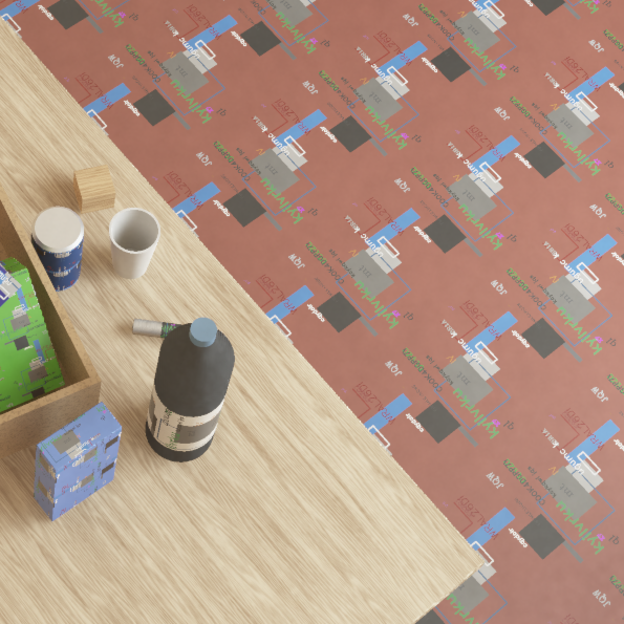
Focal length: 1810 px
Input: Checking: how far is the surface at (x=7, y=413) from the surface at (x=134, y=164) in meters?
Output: About 1.08 metres, straight-line.
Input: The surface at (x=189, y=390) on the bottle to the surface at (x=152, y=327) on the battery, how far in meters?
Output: About 0.28 metres apart.
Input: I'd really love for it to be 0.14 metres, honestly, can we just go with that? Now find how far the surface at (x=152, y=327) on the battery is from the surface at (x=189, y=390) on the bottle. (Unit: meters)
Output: Looks like 0.28 metres.
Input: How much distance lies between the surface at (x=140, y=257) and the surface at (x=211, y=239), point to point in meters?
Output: I'd say 0.81 metres.
